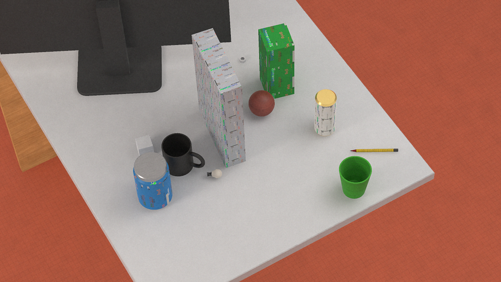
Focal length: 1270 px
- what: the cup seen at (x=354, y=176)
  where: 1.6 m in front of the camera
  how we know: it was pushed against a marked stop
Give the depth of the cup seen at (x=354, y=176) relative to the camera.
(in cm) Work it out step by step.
Depth = 160.0 cm (given)
Answer: 160.0 cm
